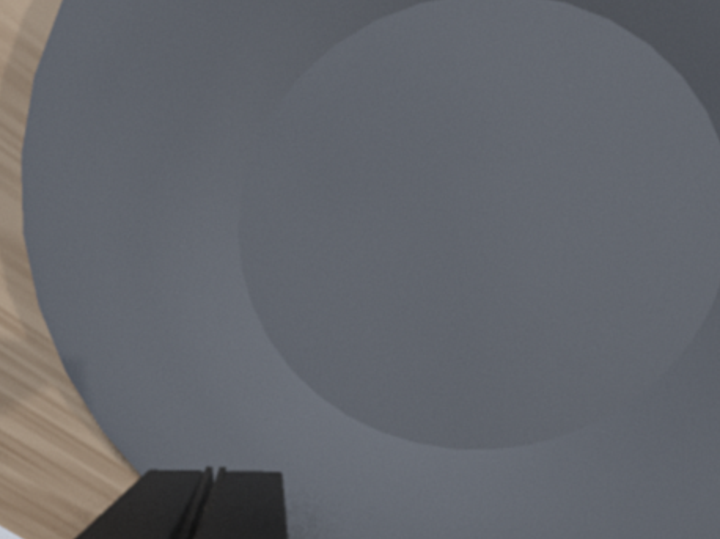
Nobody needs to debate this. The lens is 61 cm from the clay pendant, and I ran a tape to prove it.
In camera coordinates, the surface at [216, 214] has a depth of 15 cm.
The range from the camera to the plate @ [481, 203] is 14.7 cm.
